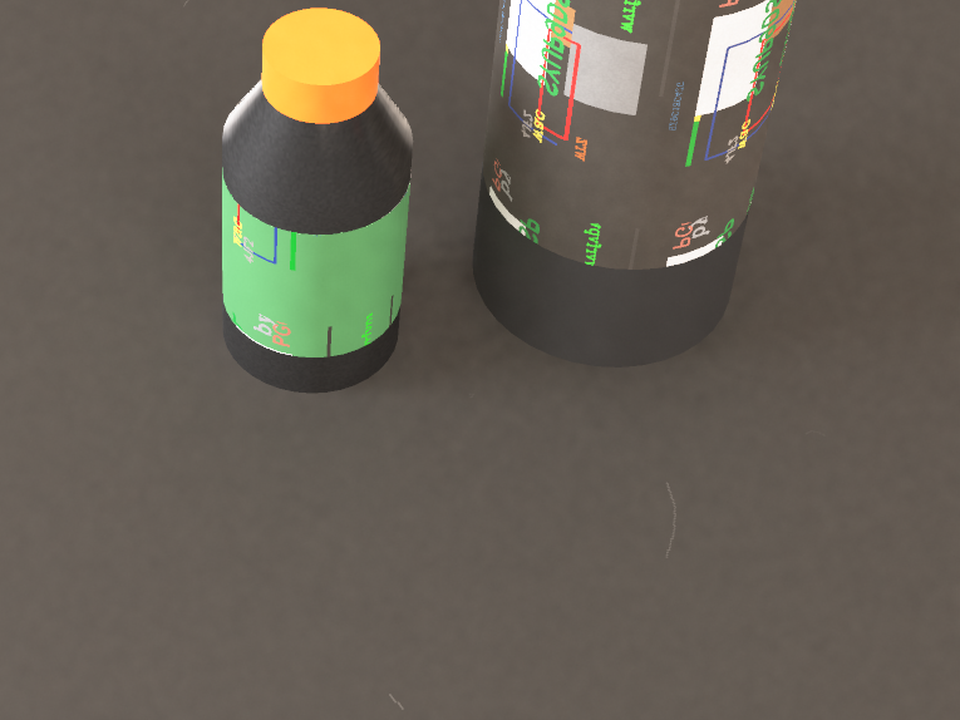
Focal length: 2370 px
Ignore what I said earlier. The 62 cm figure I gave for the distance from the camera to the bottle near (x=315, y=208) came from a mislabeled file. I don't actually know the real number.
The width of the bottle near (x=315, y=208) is 5 cm.
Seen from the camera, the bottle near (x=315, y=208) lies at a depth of 61 cm.
